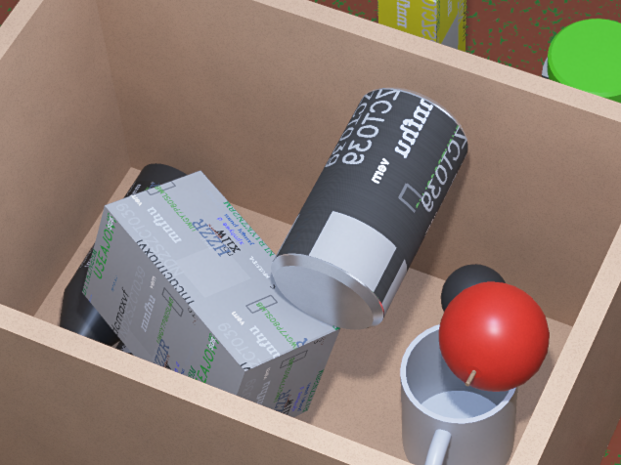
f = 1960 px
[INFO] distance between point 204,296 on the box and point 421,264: 23.6 centimetres
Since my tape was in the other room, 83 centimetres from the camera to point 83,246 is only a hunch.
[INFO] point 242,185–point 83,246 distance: 11.2 centimetres
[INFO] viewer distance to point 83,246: 128.9 centimetres
